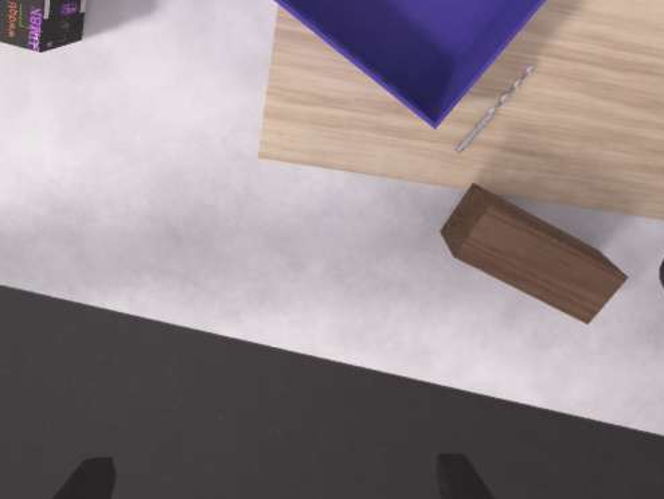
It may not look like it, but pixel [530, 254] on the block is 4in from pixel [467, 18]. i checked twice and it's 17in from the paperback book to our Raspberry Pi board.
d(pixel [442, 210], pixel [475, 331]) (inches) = 3
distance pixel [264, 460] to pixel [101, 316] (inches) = 14
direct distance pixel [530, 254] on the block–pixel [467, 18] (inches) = 4
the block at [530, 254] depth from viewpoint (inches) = 10
